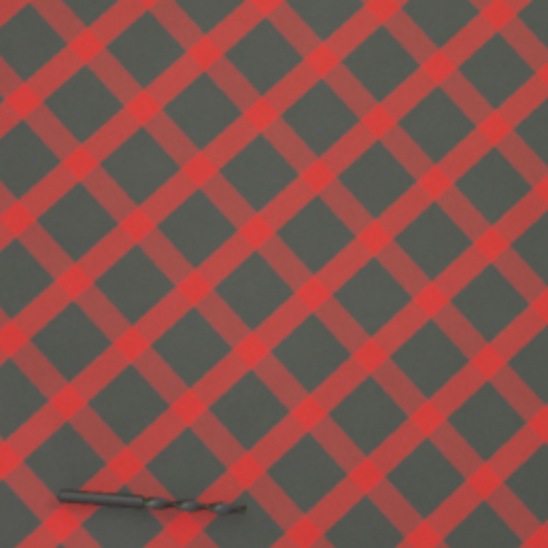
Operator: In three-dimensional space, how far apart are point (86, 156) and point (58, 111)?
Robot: About 2 centimeters apart.
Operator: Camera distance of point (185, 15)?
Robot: That's 27.2 centimeters.
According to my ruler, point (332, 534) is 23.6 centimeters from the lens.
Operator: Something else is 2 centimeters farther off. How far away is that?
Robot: It works out to 25.6 centimeters.
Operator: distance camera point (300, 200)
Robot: 26.3 centimeters.
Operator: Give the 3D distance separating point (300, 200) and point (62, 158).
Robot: I get 9.4 centimeters.
